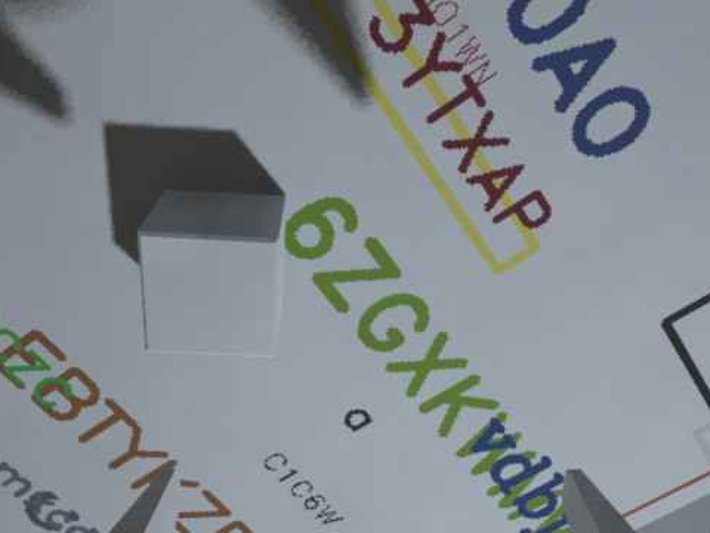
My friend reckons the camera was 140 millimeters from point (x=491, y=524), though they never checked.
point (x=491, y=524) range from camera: 280 millimeters
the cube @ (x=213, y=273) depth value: 185 millimeters
